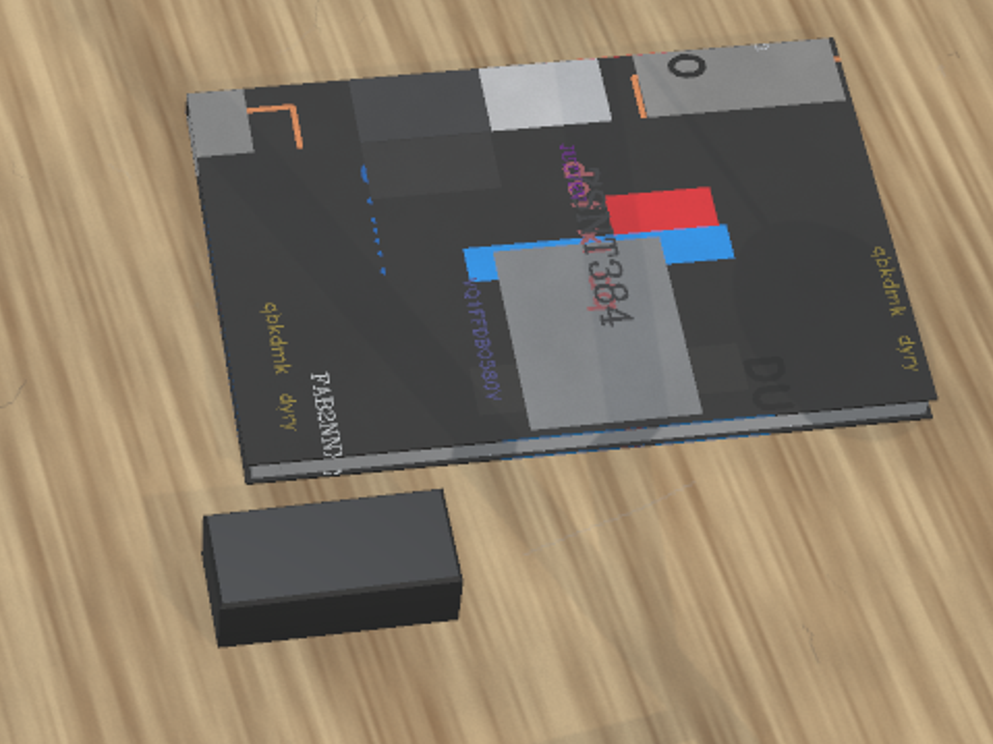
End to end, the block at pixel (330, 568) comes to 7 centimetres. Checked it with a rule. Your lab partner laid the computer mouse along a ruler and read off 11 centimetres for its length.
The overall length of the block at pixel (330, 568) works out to 7 centimetres.
